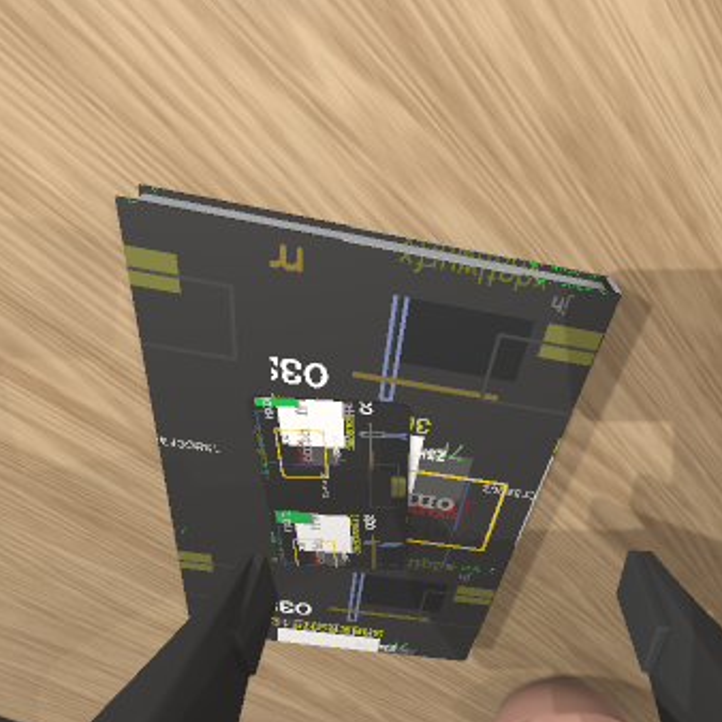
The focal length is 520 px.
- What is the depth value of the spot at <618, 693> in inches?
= 10.7
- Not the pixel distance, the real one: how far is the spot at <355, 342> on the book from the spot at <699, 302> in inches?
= 4.3
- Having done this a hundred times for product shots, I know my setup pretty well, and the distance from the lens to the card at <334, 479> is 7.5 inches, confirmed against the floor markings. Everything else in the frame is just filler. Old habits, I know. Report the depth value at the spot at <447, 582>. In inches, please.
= 8.4
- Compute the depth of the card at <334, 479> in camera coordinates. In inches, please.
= 7.5
